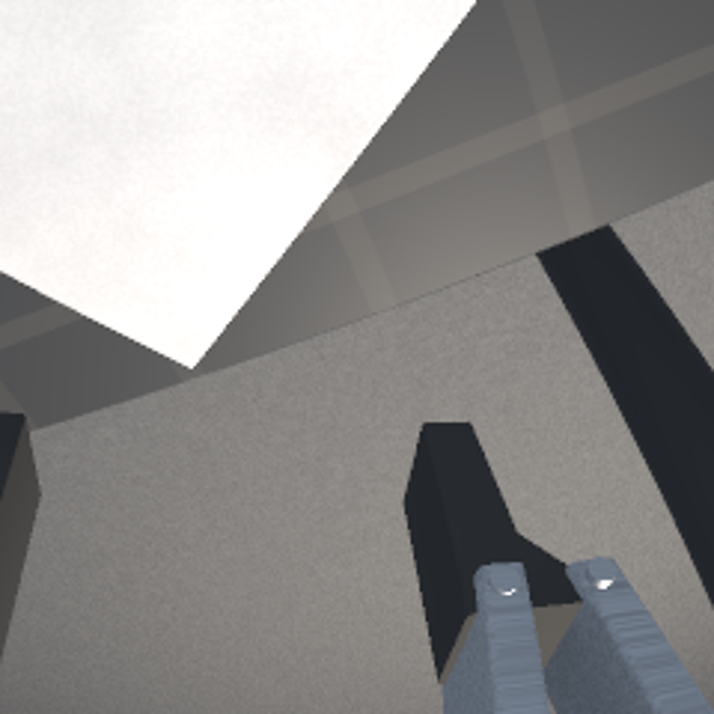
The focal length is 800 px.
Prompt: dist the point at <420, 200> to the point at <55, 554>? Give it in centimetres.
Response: 133 centimeters

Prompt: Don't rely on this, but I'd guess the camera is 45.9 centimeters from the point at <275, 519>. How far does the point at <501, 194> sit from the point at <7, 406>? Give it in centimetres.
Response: 15.2 centimeters

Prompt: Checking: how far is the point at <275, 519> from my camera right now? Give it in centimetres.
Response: 131.6 centimeters

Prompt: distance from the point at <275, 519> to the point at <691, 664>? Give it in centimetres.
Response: 132.3 centimeters

